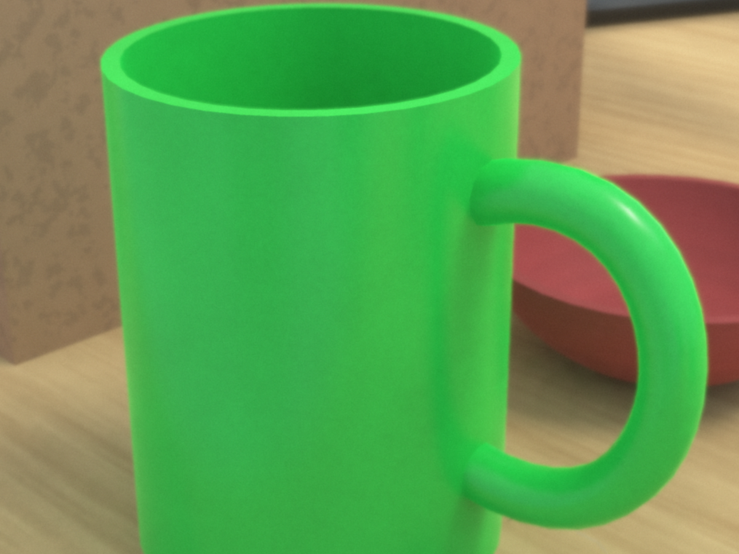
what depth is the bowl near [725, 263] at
roughly 13.5 inches
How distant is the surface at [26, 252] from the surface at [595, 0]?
roughly 13.6 inches
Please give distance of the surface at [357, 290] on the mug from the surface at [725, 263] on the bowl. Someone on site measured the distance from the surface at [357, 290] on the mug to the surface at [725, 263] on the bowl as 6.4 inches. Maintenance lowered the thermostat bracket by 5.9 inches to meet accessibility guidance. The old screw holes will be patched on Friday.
6.4 inches
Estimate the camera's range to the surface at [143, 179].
roughly 8.5 inches
